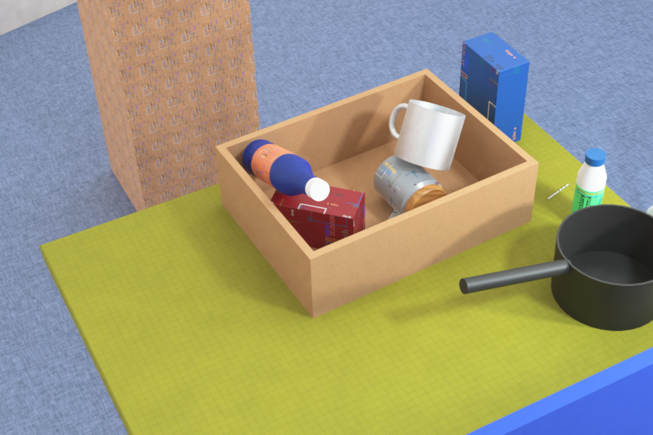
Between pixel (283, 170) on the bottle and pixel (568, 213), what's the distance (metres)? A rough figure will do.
0.5 metres
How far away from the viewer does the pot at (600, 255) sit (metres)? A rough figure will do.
1.7 metres
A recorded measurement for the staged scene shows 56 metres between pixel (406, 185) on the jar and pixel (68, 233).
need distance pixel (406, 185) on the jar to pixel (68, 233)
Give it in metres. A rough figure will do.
That 56 metres doesn't fit this picture. I'd estimate 1.7 metres.
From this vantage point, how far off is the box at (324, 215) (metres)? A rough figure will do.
1.6 metres
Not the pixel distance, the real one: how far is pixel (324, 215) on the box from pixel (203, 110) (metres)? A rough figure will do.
1.4 metres
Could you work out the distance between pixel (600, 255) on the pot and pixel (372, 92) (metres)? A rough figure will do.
0.5 metres
